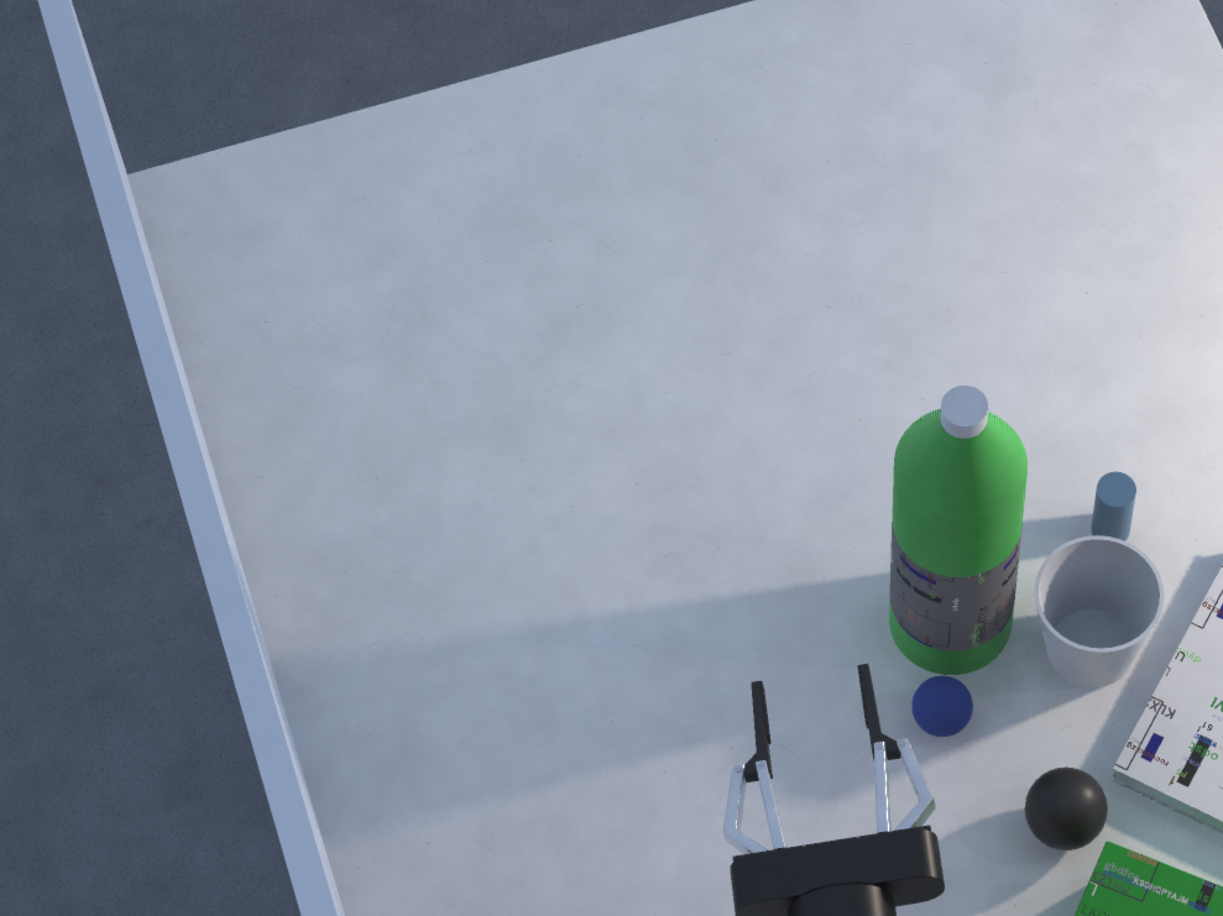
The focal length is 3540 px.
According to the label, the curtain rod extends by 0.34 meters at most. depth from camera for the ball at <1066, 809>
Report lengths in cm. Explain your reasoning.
True size ≈ 5.5 cm
Edge pixels: (1025, 809), (1107, 809)
Size in pixels = 1107 - 1025 = 82 px
Depth = focal length · true size / size in pixels = 3540 · 5.5 / 82 = 237.4 cm
